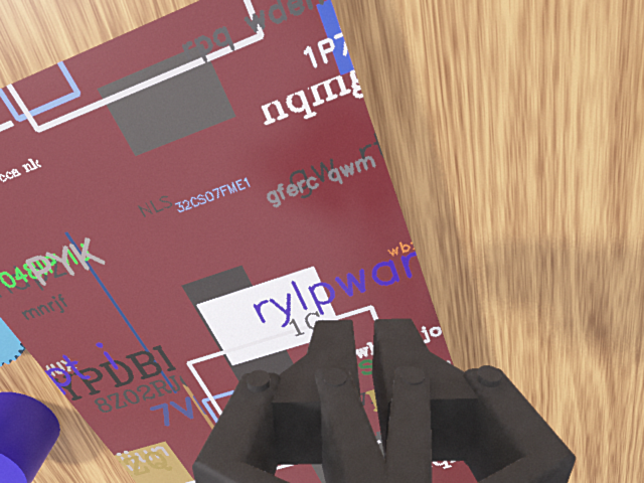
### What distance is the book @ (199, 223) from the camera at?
16.1 centimeters

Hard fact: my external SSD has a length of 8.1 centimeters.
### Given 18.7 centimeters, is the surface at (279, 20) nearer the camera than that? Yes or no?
yes

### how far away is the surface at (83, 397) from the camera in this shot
19.6 centimeters

